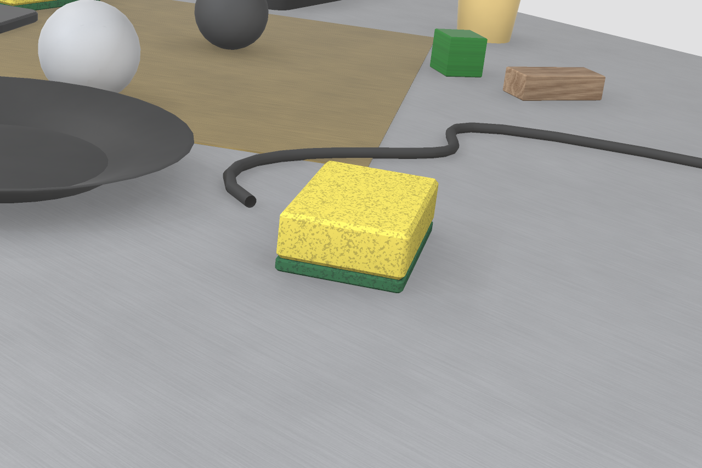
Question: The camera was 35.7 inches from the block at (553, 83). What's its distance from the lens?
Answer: That's 35.7 inches.

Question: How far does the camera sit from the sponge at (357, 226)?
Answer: The depth is 20.7 inches.

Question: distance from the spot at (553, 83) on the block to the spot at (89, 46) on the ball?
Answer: I get 14 inches.

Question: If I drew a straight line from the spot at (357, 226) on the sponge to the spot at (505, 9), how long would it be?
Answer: Straight line: 24.1 inches.

